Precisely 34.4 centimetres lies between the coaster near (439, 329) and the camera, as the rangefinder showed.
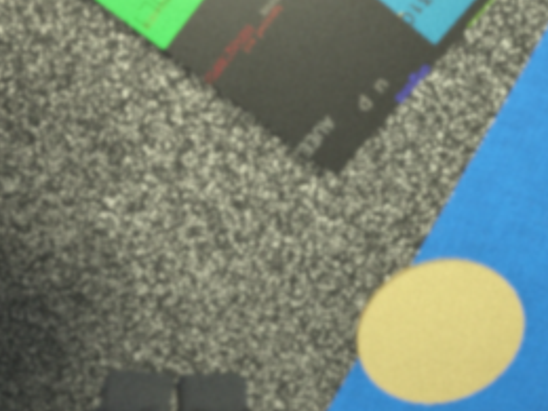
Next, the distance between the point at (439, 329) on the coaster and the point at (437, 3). I get 15.1 centimetres.
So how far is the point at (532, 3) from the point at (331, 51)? I get 8.5 centimetres.
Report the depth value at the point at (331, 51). The camera is 26.4 centimetres from the point at (331, 51).
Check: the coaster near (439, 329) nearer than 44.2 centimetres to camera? Yes
